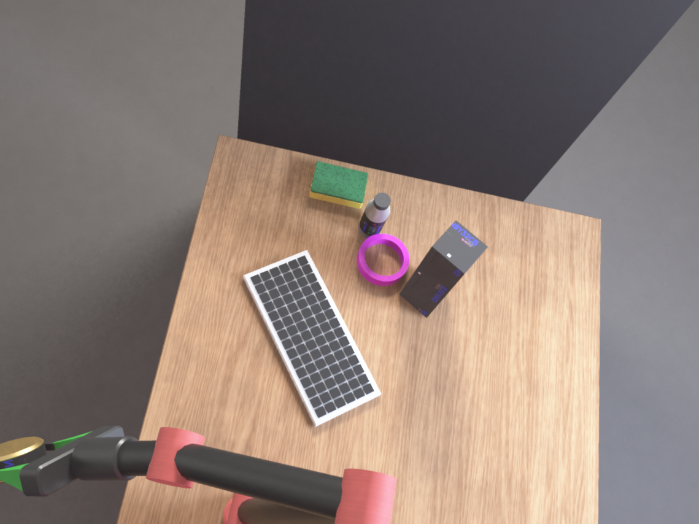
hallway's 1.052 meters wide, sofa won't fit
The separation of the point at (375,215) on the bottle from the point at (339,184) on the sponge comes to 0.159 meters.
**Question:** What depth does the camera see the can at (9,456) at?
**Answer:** 1.203 meters from the camera.

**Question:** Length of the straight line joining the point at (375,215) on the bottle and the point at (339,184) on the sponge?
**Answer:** It comes to 0.159 meters.

